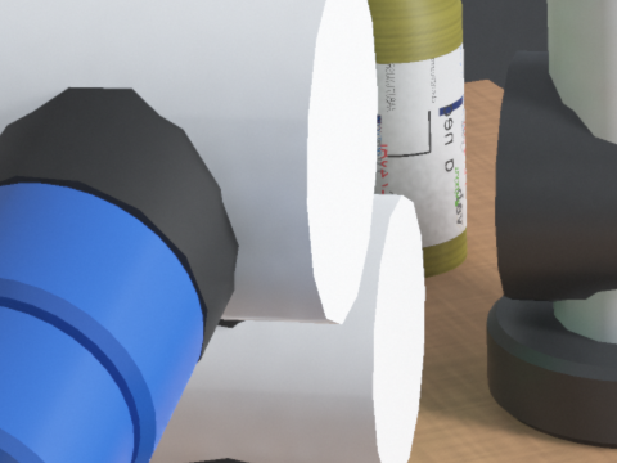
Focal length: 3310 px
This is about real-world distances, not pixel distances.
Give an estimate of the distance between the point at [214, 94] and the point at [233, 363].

9.1 inches.

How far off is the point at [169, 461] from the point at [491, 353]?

12.2 inches.

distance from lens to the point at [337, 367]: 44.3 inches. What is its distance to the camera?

44.3 inches.

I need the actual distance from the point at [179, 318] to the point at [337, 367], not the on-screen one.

10.6 inches.

